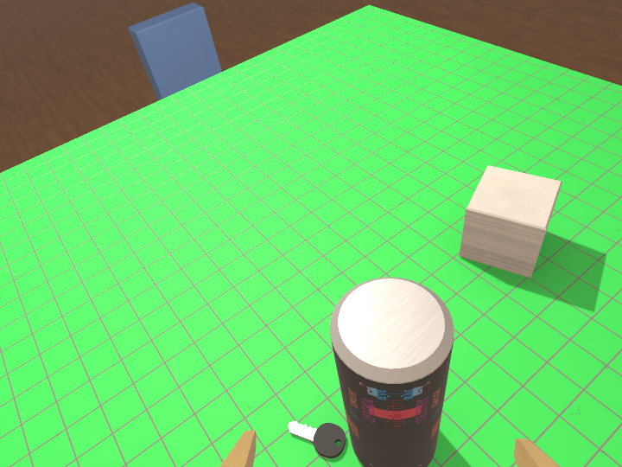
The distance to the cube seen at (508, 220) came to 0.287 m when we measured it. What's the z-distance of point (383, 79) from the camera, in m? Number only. 0.52
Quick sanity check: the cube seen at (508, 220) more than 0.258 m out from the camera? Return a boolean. true
